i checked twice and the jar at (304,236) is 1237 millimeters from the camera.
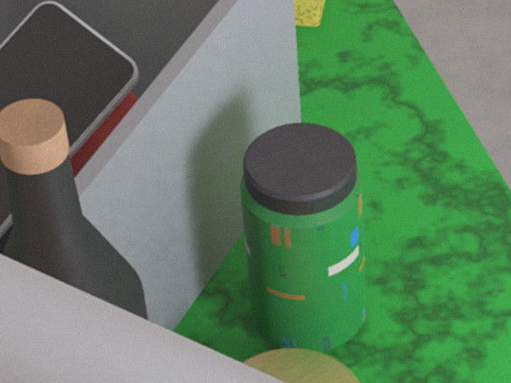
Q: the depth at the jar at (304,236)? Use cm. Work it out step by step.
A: Depth ~ 123.7 cm (from the question)
There's nothing to calculate: the depth is 123.7 cm.
